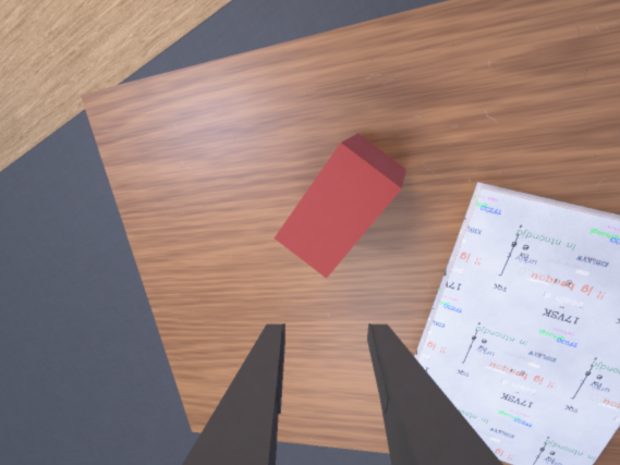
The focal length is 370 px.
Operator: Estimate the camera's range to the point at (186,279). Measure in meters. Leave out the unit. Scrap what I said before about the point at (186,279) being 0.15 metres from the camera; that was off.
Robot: 0.375
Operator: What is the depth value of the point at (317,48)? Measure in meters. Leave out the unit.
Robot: 0.27
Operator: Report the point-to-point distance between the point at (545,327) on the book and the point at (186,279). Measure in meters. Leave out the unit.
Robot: 0.313
